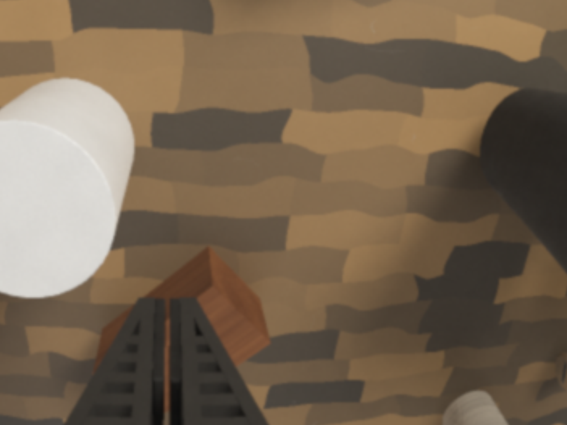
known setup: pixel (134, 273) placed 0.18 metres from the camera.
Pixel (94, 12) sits 0.15 metres from the camera.
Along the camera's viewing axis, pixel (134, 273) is 0.18 metres out.
